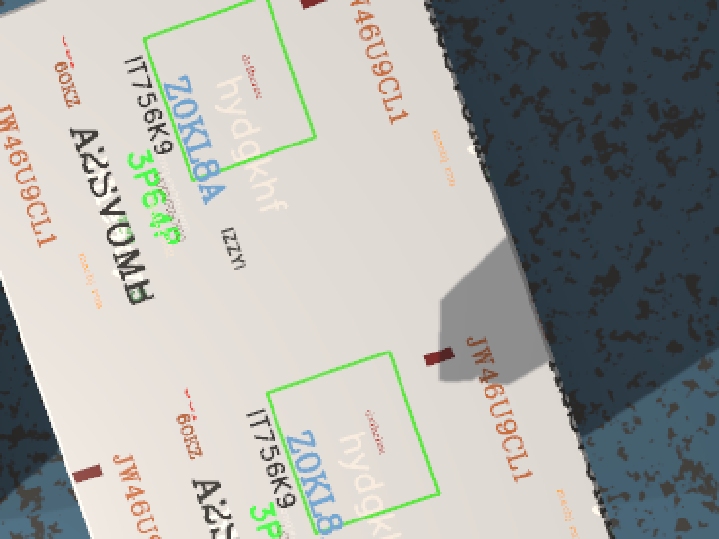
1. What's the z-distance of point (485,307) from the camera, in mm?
145
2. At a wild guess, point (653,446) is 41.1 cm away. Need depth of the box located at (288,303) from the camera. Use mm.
145
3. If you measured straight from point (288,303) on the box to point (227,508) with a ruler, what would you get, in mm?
35
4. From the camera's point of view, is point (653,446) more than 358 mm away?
No
